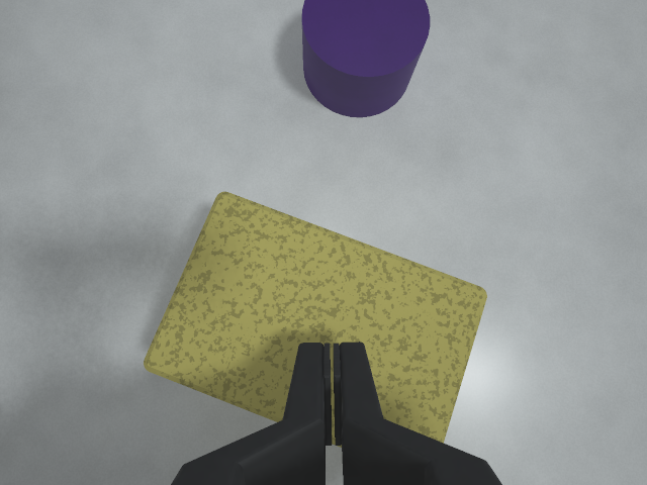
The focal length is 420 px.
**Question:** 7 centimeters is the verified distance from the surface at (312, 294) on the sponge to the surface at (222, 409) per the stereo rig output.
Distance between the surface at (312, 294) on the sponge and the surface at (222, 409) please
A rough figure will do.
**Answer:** 7 centimeters

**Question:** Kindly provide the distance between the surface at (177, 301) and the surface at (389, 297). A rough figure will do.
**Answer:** 7 centimeters

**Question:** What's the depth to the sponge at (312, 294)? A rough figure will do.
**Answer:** 14 centimeters

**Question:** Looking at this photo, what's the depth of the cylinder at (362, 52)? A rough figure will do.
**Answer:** 17 centimeters

